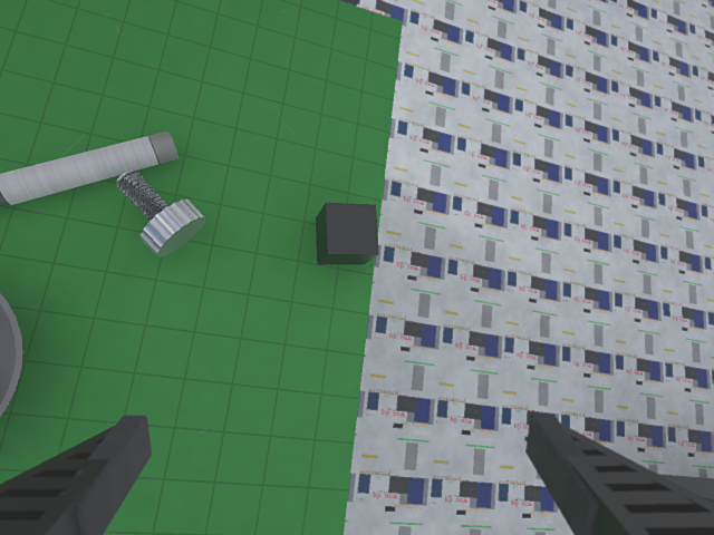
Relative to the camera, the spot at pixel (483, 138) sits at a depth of 127.5 cm.
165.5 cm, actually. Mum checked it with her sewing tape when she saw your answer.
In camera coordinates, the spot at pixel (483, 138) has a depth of 165.5 cm.
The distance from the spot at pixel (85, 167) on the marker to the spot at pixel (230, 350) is 18.9 cm.
